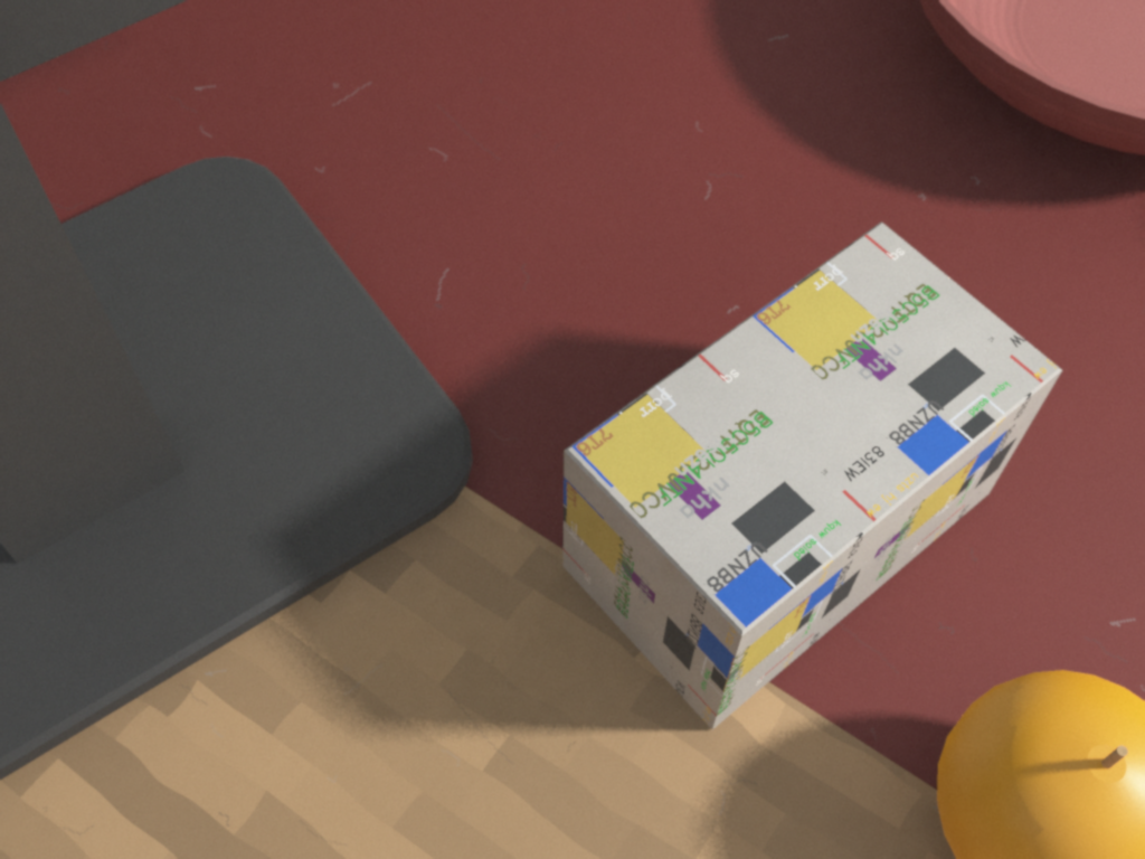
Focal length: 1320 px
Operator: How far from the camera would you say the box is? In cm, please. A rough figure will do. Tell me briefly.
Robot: It's roughly 34 cm from the lens.
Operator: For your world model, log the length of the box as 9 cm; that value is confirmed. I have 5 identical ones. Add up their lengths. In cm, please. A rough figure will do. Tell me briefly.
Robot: Going by the figure you gave, it's 45 cm.
